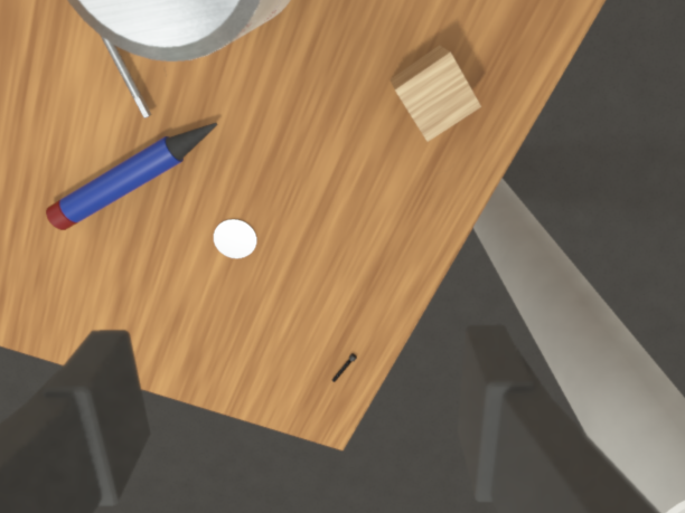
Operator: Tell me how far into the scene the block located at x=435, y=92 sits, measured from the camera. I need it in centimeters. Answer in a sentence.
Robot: It's roughly 24.5 cm from the lens.
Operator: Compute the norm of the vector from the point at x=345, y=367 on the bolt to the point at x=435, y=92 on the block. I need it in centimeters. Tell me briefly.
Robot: ~17.8 cm
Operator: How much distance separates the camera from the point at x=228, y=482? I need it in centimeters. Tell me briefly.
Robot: Depth: 155.7 cm.
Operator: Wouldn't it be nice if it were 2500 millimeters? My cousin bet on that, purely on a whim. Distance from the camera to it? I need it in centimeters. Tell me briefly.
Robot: 155.7 cm, roughly.
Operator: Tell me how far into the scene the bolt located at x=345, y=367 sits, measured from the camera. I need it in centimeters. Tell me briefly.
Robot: 34.4 cm or so.
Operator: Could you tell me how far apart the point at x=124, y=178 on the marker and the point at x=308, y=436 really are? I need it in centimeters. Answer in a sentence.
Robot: That's roughly 20.7 cm.
